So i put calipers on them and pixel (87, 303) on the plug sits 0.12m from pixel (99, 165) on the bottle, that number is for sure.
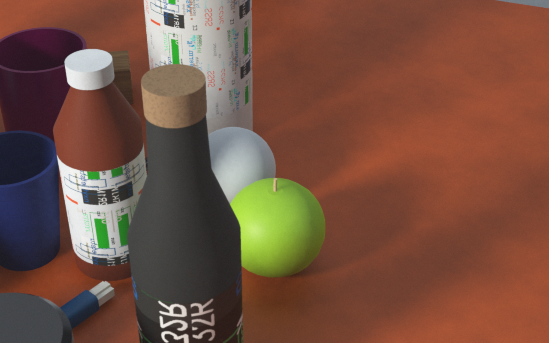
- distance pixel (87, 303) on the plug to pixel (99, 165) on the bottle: 0.12m.
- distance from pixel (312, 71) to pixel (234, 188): 0.316m.
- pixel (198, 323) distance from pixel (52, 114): 0.408m.
